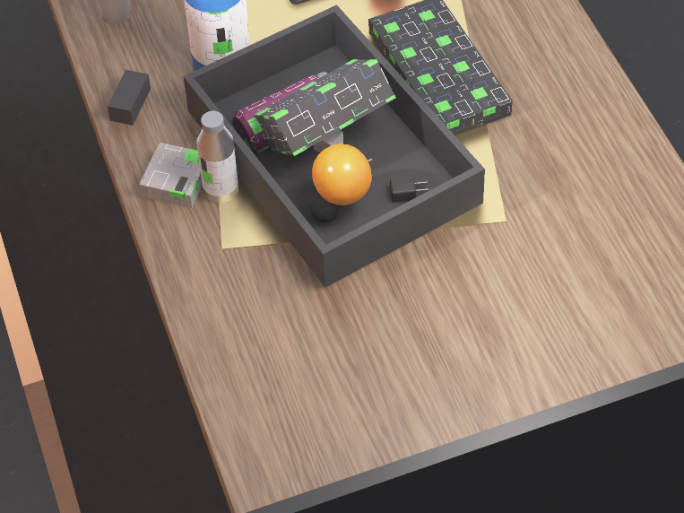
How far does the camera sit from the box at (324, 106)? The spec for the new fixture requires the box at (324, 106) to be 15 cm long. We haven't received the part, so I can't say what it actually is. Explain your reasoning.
True size ≈ 18.4 cm
Edge pixels: (267, 138), (383, 73)
Size in the image = √((383 − 267)² + (138 − 73)²) = 133 px
Focal length ≈ 1770 px
Depth = focal length × true size / size in the image = 1770 × 18.4 / 133 = 244.9 cm
